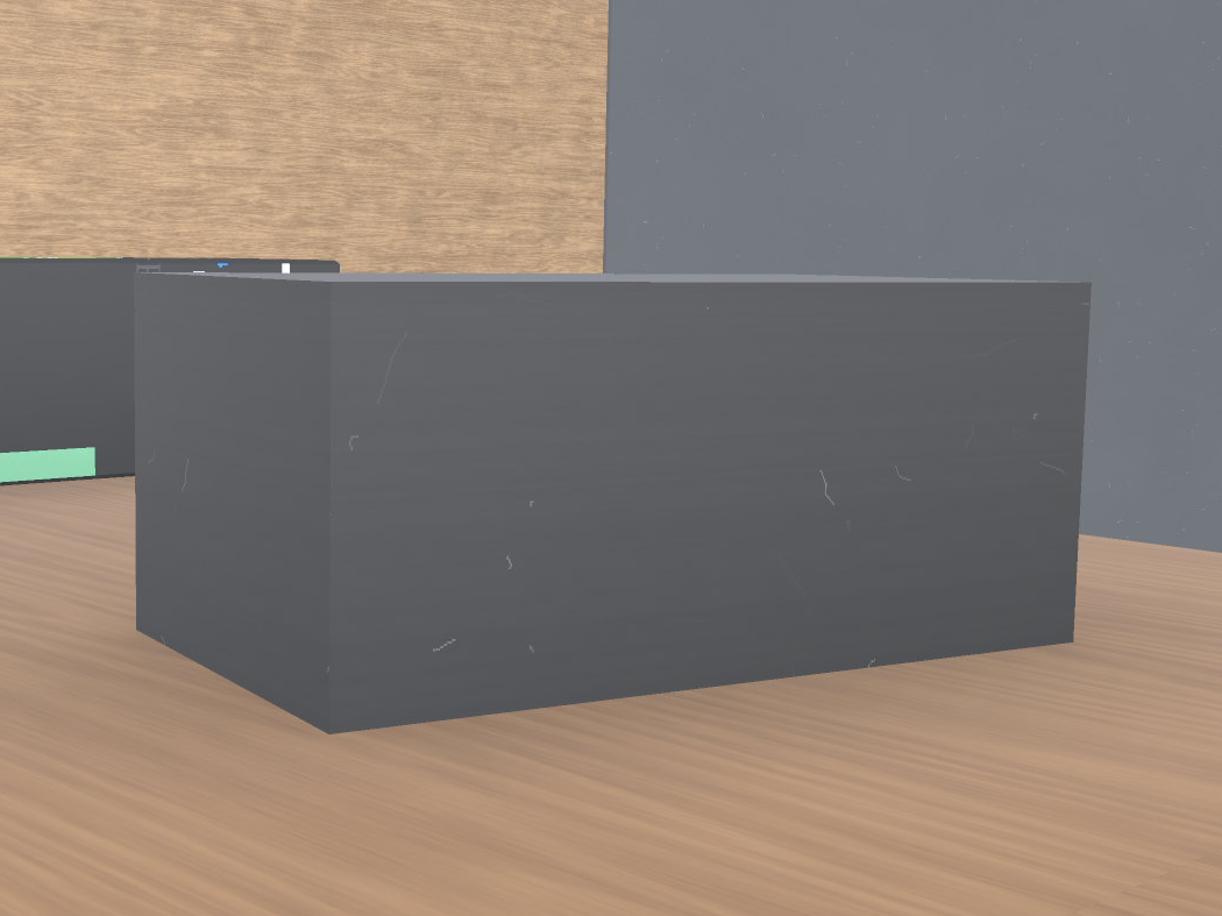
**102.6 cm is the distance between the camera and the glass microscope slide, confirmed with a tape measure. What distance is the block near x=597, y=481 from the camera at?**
18.4 cm, roughly.

